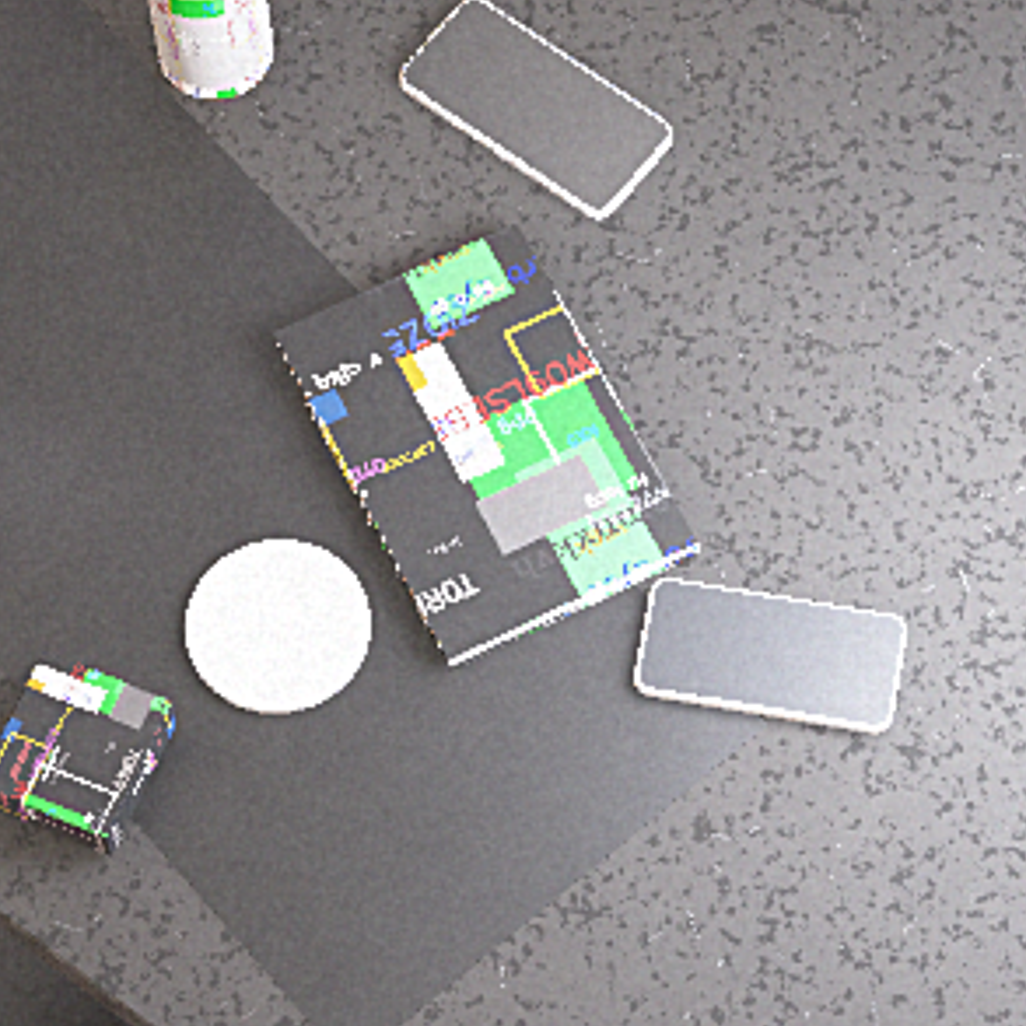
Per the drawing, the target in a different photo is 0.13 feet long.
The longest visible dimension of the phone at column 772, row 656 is 0.5 feet.
